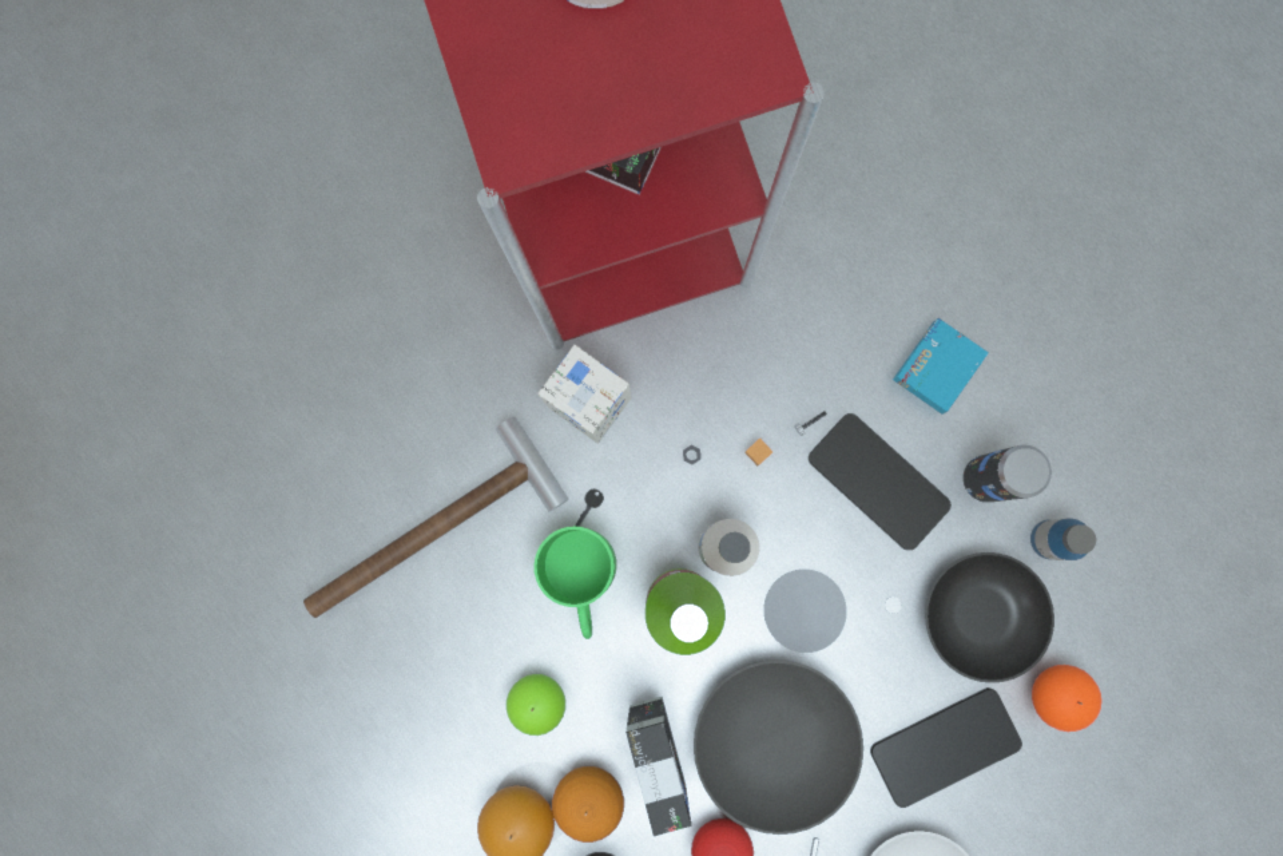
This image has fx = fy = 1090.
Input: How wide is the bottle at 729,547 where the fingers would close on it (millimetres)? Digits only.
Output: 58
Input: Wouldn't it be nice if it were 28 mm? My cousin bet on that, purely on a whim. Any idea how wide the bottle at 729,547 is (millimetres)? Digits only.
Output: 58
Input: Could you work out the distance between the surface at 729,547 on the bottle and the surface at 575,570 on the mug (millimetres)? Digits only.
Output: 230
